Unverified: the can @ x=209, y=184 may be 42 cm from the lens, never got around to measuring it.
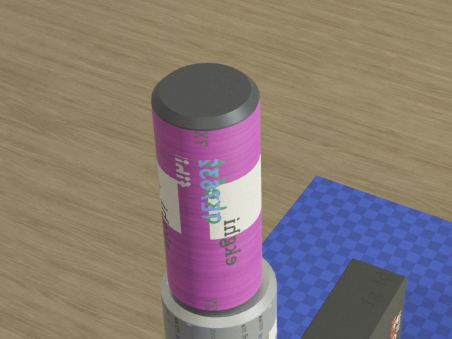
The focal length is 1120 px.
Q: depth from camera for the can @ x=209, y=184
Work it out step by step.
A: Actual size ≈ 5.2 cm
Edge pixels: (159, 188), (261, 186)
Apparent size = sqrt((261 - 159)^2 + (188 - 186)^2) = 102 px
Depth = focal length * actual size / apparent size = 1120 * 5.2 / 102 = 57.1 cm
